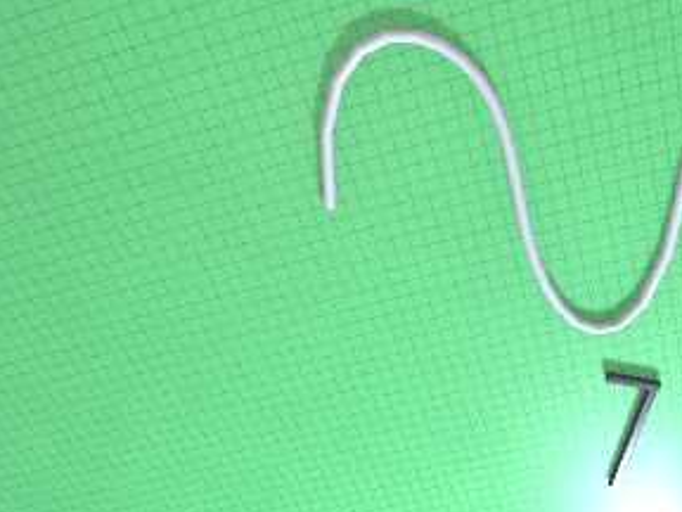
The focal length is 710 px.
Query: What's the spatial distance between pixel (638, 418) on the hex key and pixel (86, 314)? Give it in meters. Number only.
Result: 0.301
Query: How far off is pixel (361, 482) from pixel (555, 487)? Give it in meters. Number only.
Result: 0.117
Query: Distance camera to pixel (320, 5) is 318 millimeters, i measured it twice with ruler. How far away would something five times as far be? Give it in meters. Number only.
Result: 1.59
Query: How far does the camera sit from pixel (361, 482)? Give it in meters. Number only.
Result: 0.422
